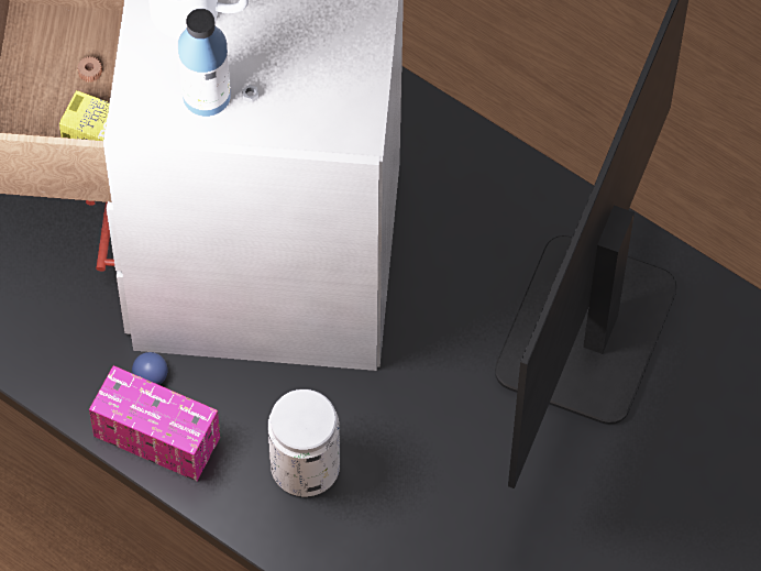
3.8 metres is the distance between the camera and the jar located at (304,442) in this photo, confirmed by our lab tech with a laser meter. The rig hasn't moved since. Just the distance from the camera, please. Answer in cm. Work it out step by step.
Depth = 380.0 cm, as given
There's nothing to calculate: the depth is 380.0 cm.
